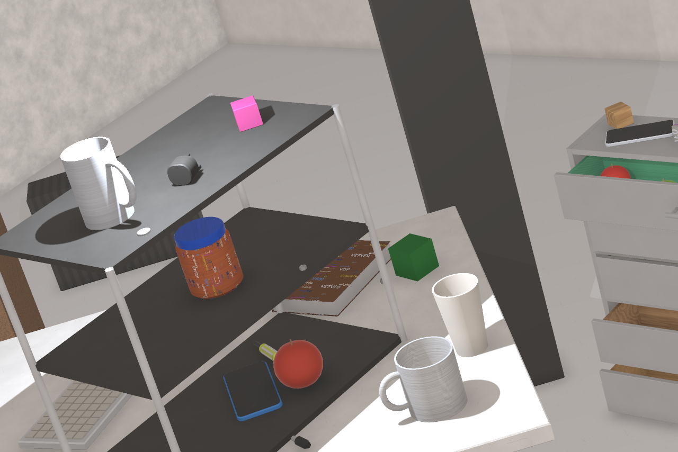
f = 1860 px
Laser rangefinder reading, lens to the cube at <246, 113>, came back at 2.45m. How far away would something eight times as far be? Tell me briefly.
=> That would be 19.6m.
